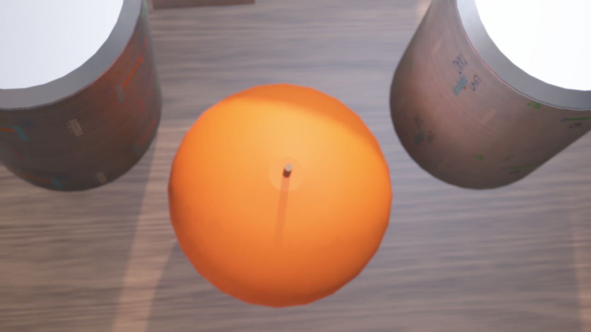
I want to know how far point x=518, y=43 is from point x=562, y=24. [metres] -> Around 0.013 meters
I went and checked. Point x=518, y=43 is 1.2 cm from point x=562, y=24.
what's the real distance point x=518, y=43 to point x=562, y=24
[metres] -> 0.012 meters
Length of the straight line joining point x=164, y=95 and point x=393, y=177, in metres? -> Around 0.082 meters
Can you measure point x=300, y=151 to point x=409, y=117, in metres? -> Around 0.054 meters
